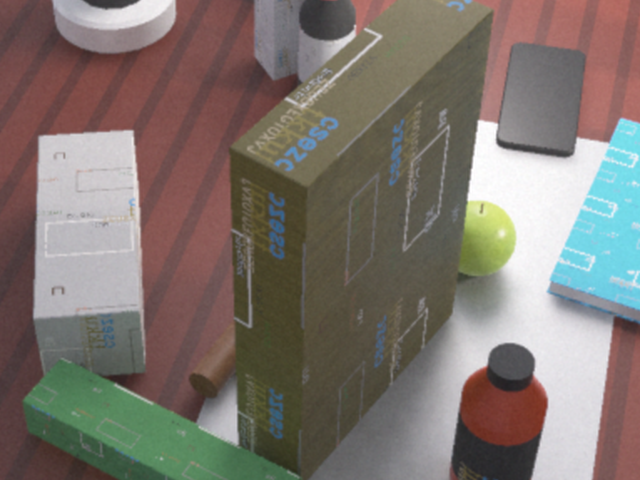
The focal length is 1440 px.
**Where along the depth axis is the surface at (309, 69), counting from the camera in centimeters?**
125.1

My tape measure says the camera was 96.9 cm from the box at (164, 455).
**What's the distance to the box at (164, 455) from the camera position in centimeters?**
96.9

